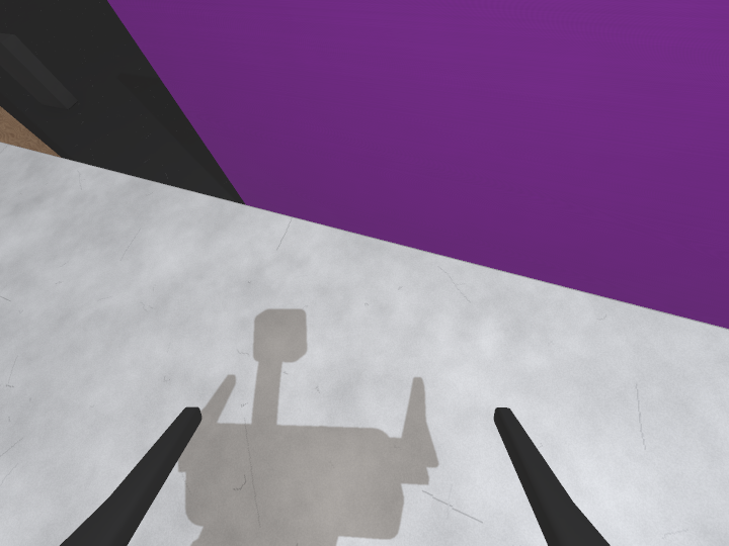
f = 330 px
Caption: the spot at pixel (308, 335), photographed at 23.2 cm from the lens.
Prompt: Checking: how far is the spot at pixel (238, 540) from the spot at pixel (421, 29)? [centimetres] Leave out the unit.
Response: 50.4

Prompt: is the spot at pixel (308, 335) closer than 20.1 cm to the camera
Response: no

